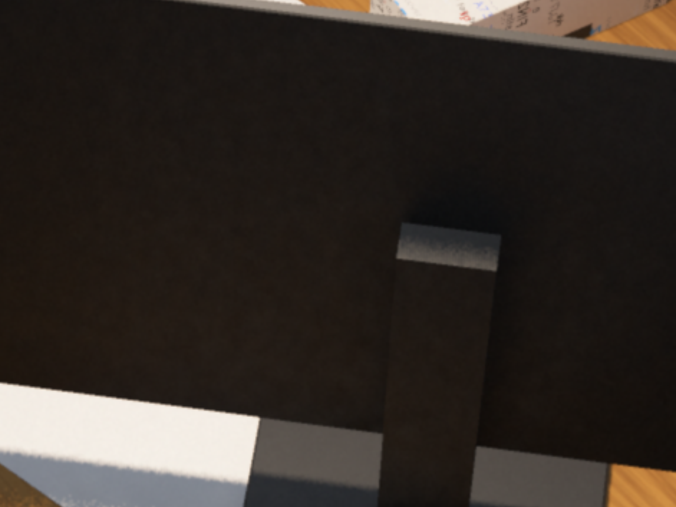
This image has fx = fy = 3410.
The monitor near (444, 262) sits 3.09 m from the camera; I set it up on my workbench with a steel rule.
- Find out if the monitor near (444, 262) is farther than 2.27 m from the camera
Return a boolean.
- True
